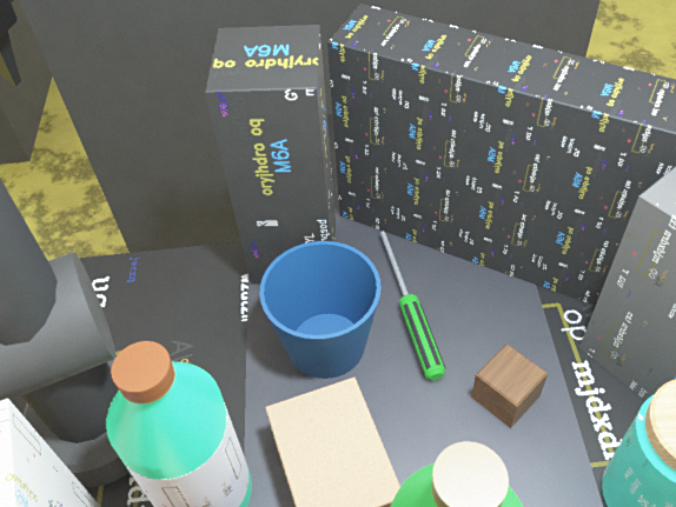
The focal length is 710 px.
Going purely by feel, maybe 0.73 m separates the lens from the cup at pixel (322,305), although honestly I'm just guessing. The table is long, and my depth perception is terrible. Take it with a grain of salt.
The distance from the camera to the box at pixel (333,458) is 0.465 m.
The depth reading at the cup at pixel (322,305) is 0.58 m.
